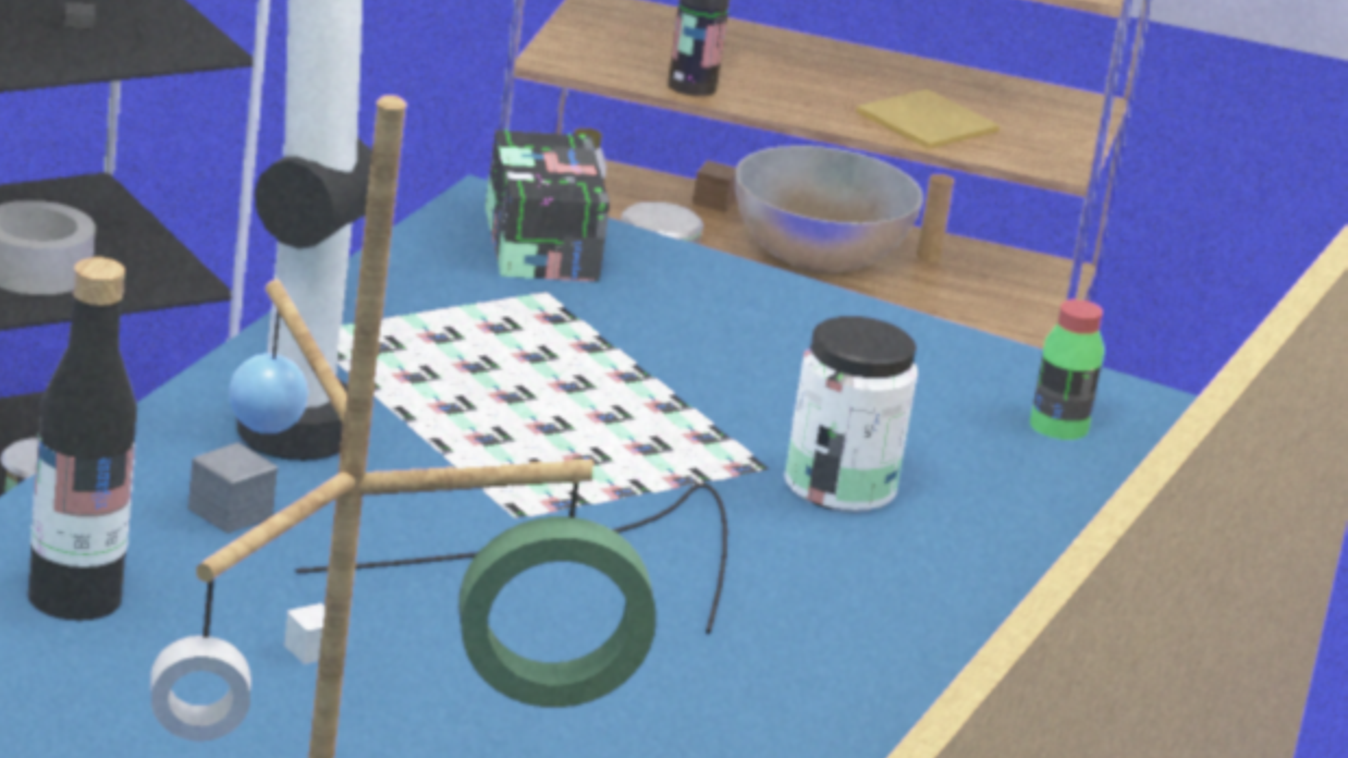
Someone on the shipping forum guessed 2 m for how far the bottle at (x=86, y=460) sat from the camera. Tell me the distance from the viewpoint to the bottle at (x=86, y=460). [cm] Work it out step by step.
True size ≈ 5.8 cm
Endpoints: (40, 436), (133, 443)
Apparent size = √((133 - 40)² + (443 - 436)²) = 93 px
Focal length ≈ 4110 px
Depth = focal length × true size / apparent size = 4110 × 5.8 / 93 = 256.3 cm
